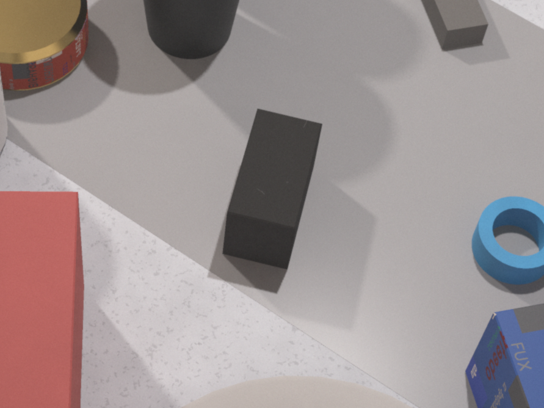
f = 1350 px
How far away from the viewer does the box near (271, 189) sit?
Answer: 742 millimetres or so.
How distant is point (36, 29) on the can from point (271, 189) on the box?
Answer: Around 179 millimetres.
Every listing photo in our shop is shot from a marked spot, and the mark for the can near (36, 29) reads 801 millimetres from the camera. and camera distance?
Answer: 801 millimetres, going by the figure you gave.
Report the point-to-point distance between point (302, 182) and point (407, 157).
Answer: Straight line: 98 millimetres.
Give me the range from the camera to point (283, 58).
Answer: The depth is 850 millimetres.
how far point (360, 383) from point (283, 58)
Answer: It comes to 225 millimetres.
